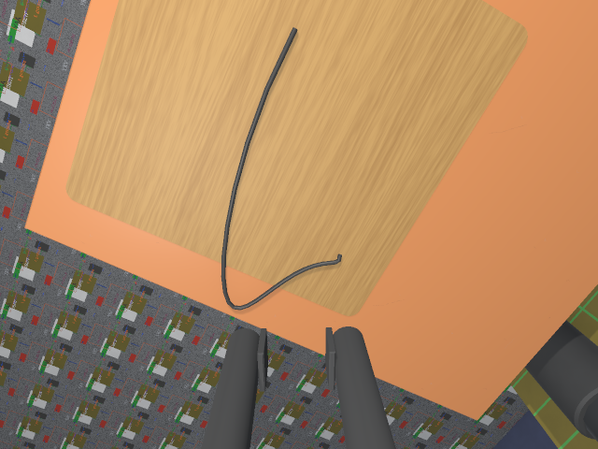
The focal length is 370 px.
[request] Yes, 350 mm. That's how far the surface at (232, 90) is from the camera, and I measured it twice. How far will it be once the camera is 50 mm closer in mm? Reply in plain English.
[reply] Going by the figure you gave, it's 300 mm.
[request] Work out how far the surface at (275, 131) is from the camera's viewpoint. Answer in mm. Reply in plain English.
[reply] Depth: 363 mm.
